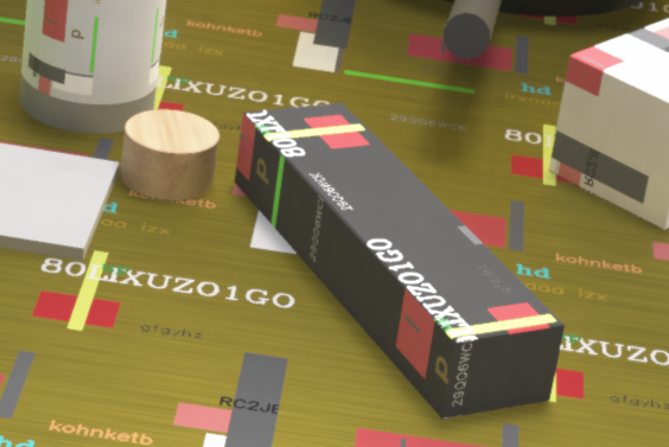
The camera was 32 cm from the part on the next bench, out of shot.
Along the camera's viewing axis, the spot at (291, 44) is 126 cm out.
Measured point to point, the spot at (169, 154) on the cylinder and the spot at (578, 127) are 19.8 cm apart.
